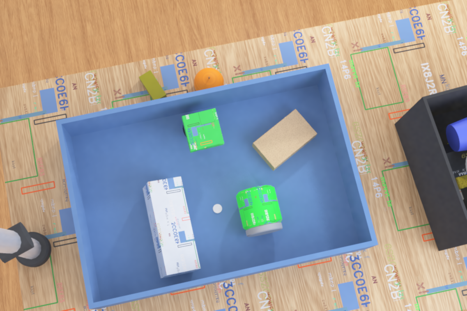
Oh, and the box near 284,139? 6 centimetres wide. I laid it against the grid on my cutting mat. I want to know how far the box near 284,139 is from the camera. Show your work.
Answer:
Physical size = 6.0 cm (as stated)
Edges: (273, 126), (295, 152)
Size in the image = sqrt((295 - 273)^2 + (152 - 126)^2) = 34 px
Focal length: about 730 px
Distance from the camera = focal length * physical size / size in the image = 730 * 6.0 / 34 = 128.8 cm
